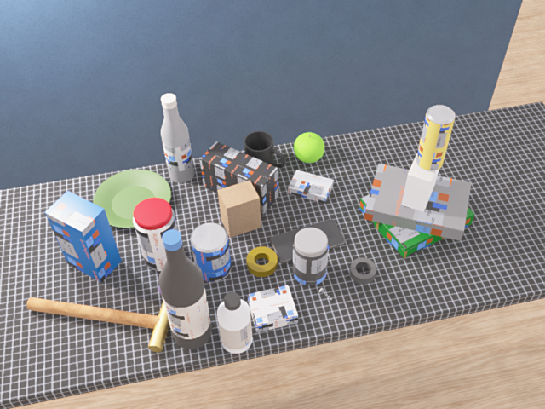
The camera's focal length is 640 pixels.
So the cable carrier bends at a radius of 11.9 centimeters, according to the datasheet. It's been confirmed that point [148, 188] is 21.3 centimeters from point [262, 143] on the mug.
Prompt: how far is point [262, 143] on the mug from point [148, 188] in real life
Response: 21.3 centimeters

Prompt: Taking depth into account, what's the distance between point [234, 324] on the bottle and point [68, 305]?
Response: 26.3 centimeters

